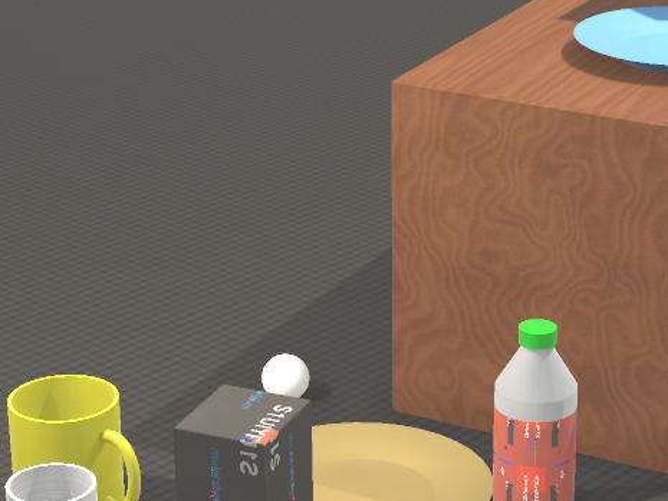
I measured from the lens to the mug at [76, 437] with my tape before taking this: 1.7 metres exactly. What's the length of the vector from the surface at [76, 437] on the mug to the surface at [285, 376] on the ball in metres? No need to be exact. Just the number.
0.3
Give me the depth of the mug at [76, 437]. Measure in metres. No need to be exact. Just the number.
1.7
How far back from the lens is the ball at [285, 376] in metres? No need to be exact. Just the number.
1.9
